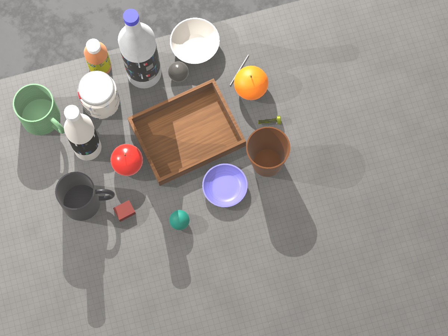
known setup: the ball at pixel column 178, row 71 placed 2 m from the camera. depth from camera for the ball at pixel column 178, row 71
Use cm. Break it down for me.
Depth ≈ 200.0 cm (from the question)
So the depth is 200.0 cm.
